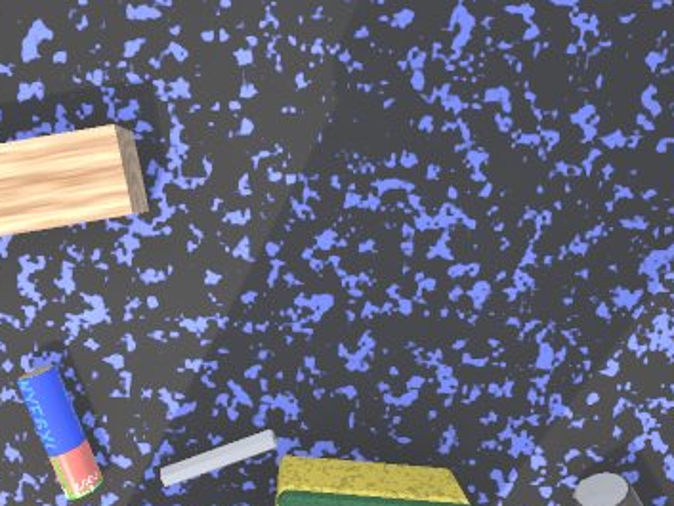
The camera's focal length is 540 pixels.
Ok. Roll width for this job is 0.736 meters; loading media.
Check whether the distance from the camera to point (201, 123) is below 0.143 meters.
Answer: No.
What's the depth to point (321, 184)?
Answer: Roughly 0.202 meters.
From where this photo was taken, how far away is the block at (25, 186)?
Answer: Roughly 0.171 meters.
